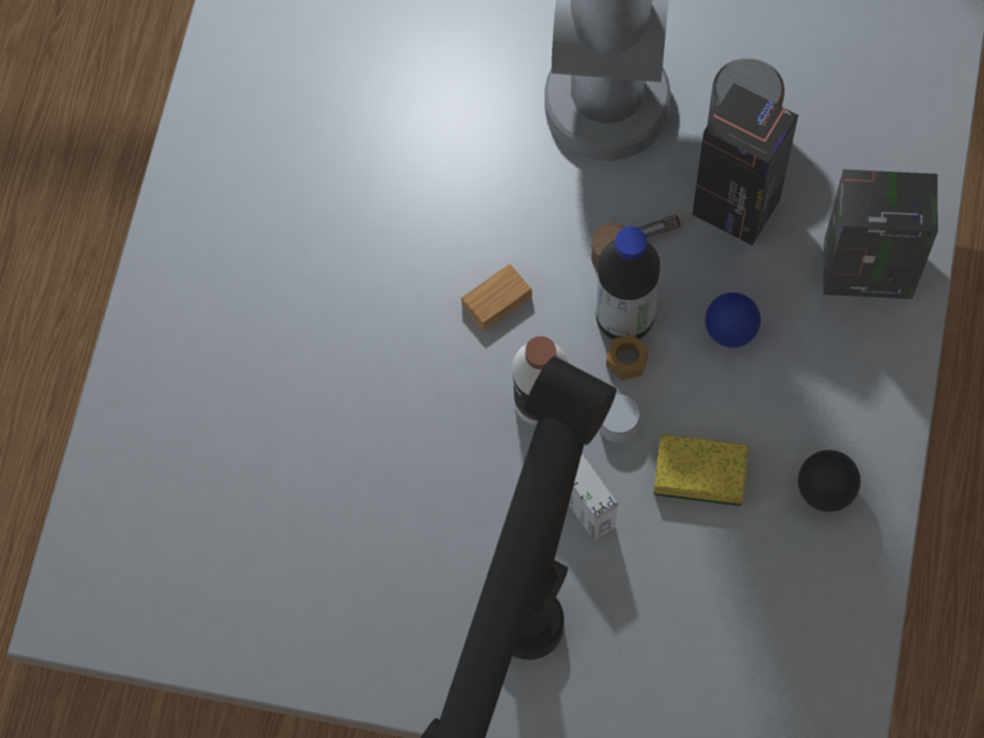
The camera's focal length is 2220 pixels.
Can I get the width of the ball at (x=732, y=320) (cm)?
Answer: I'd estimate 6 centimeters.
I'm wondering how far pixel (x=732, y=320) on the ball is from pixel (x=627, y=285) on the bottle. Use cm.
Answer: That's roughly 13 centimeters.
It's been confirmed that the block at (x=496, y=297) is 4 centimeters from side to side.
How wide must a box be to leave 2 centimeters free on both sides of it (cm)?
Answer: That comes to 8 centimeters.
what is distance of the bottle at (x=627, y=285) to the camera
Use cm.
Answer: 204 centimeters from the camera.
